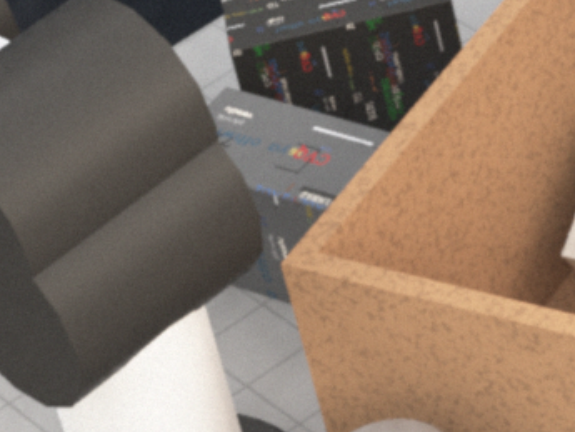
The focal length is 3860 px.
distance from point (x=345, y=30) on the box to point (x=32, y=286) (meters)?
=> 0.41
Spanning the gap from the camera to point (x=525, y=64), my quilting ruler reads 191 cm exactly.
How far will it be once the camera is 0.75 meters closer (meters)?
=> 1.16
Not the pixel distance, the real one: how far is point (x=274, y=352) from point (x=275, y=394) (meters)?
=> 0.03
